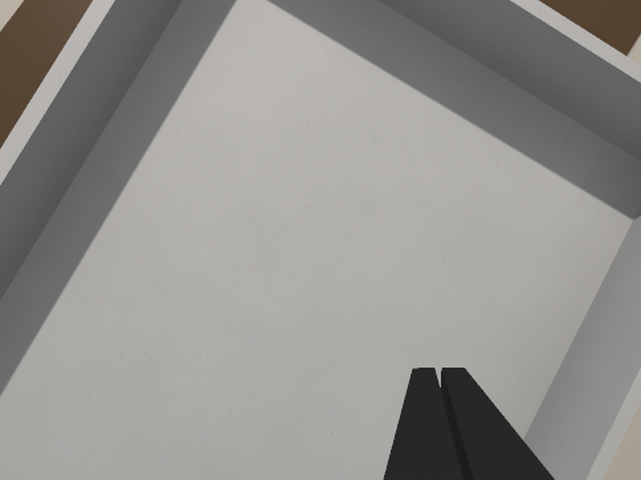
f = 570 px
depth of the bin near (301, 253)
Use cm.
25.6 centimetres
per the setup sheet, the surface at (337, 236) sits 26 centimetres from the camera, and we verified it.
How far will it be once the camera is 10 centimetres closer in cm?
16 centimetres
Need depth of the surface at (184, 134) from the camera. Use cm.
25.7 centimetres
